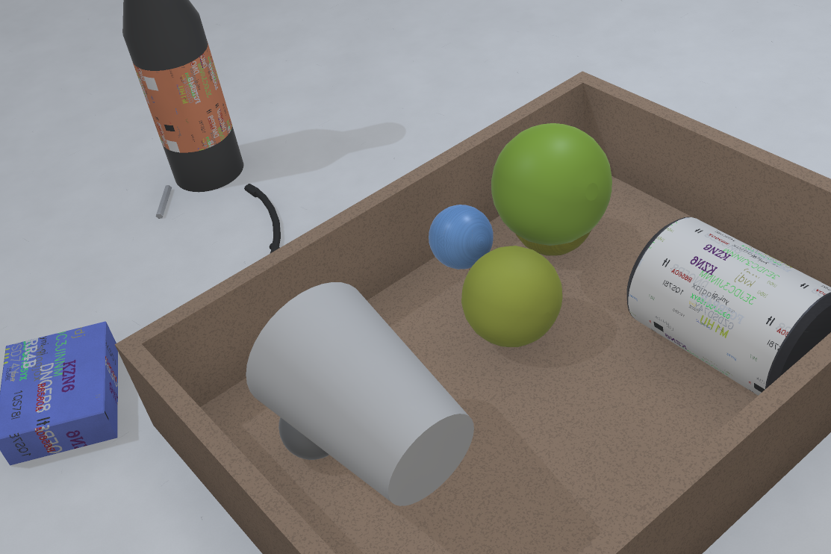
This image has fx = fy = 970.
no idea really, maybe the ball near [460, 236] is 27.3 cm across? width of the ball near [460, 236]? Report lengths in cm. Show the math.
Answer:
Distance ~ 63.1 cm
Opposite edges: (435, 257), (484, 215)
Apparent size = sqrt((484 - 435)**2 + (257 - 215)**2) = 65 px
True size = distance * apparent size / focal length = 63.1 * 65 / 970 = 4.2 cm
